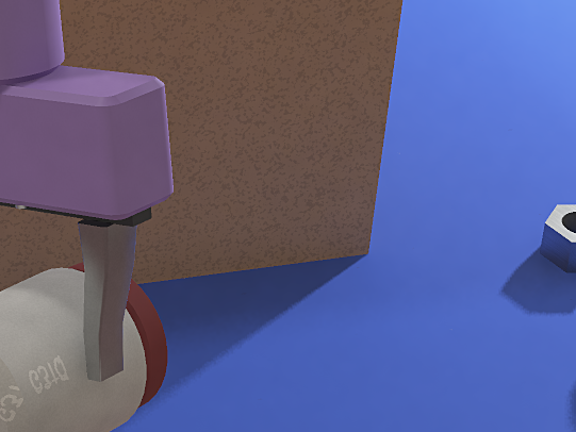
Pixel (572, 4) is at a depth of 172.1 centimetres.
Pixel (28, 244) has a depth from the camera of 135.2 centimetres.
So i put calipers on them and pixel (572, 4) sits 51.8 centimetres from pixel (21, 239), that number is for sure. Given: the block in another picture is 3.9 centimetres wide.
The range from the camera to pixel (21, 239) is 135 centimetres.
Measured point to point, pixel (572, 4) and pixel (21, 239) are 51.8 centimetres apart.
